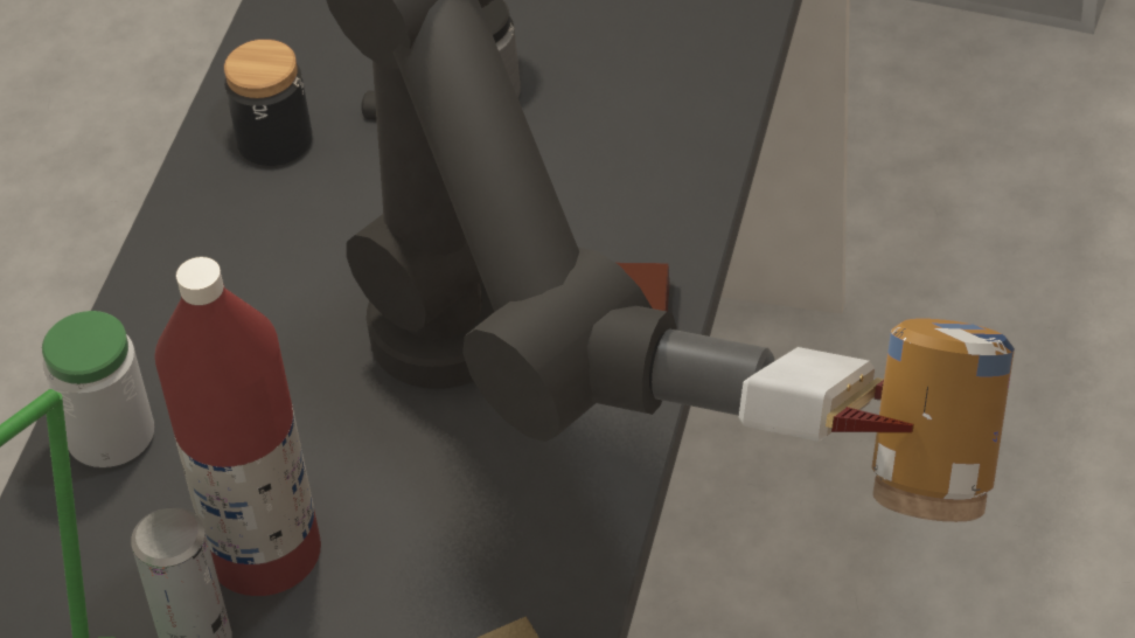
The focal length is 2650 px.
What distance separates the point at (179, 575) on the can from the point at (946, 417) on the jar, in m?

~0.56 metres

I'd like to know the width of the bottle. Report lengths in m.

~0.09 metres

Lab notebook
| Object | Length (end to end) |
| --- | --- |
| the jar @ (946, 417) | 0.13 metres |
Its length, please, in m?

0.13 metres

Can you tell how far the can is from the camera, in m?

~1.93 metres

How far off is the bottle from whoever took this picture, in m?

~1.92 metres

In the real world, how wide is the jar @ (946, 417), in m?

~0.08 metres

